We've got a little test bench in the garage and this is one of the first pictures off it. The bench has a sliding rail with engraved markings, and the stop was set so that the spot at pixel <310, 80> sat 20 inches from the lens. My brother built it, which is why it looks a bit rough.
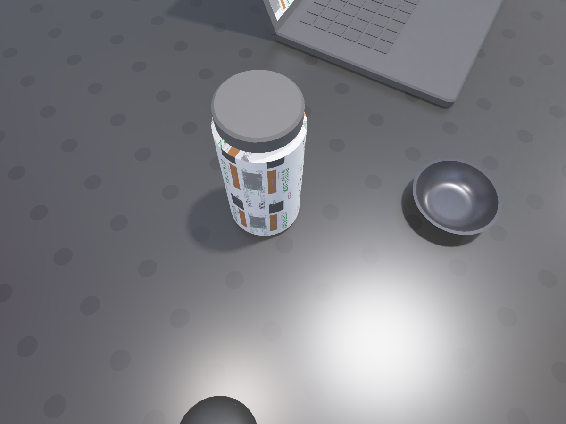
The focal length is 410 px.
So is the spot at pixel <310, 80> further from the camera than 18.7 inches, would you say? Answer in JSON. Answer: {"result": true}
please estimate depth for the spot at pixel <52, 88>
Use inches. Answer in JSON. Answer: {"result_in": 19.6}
